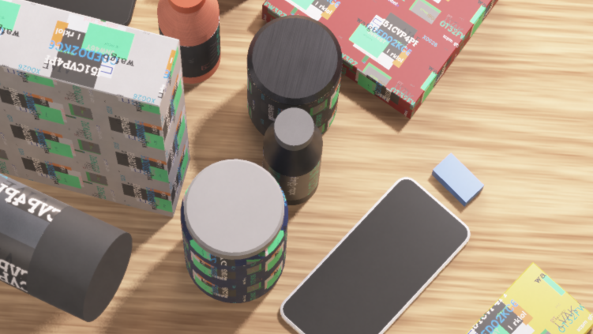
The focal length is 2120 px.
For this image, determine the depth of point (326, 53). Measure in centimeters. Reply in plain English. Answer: Point (326, 53) sits 164 centimeters from the camera.
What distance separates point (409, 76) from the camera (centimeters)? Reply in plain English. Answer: The scene depth at point (409, 76) is 172 centimeters.
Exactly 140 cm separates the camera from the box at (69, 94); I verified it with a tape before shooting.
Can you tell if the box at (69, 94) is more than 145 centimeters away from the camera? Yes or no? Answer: No.
